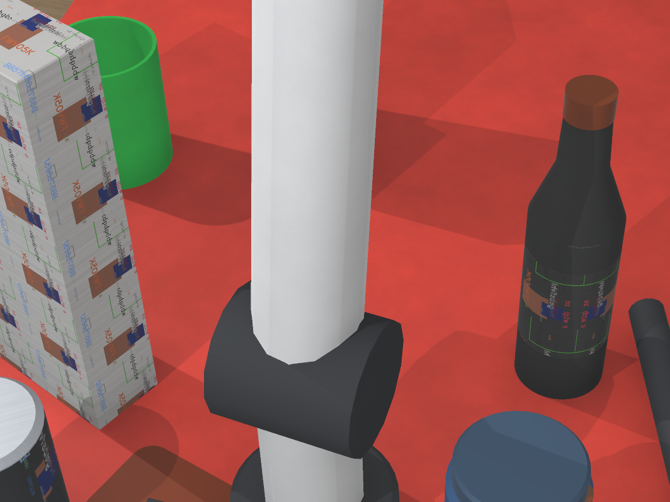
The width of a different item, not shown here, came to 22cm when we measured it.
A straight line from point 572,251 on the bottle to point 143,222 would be 38cm long.
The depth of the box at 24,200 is 76cm.
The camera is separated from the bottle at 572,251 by 79cm.
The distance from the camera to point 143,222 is 103cm.
